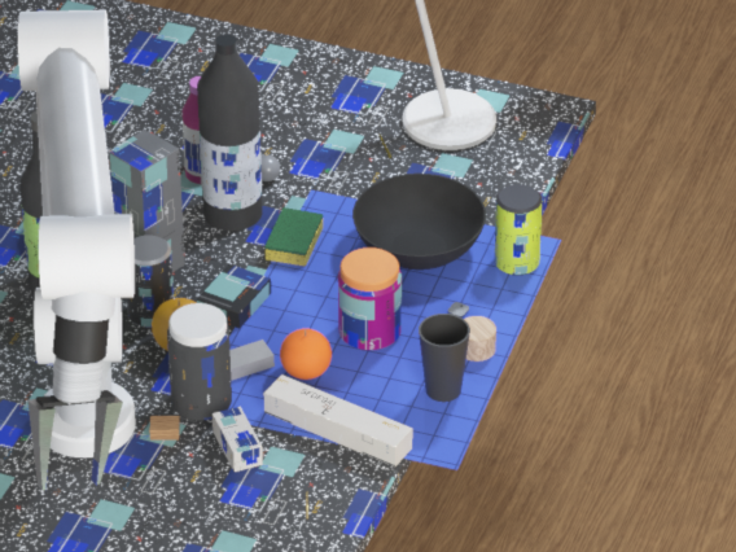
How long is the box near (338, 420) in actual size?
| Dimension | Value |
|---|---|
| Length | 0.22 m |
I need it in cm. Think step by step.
Real size = 22.0 cm (your figure)
Answer: 22.0 cm
